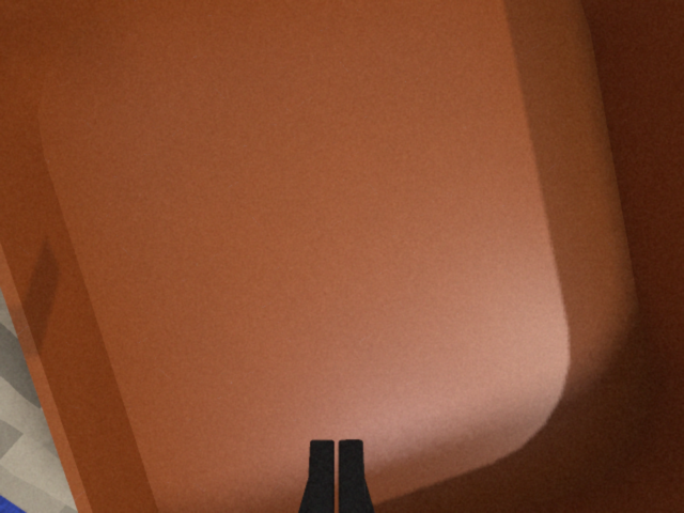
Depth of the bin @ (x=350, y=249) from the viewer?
around 274 millimetres
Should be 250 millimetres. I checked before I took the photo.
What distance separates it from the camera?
250 millimetres
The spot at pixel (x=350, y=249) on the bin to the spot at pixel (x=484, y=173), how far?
around 70 millimetres
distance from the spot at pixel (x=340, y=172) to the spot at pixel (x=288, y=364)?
around 87 millimetres
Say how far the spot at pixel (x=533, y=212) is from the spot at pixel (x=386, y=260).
around 73 millimetres
